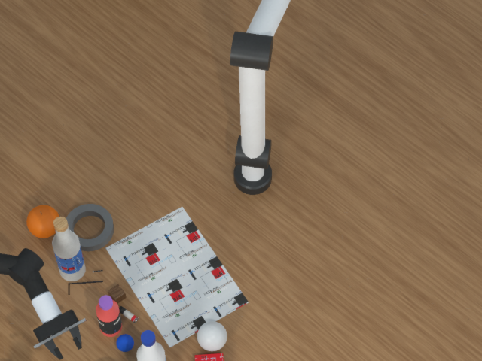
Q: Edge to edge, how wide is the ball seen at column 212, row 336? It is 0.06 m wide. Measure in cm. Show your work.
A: Actual size = 6.0 cm, as given
There's nothing to calculate: the width is 6.0 cm.
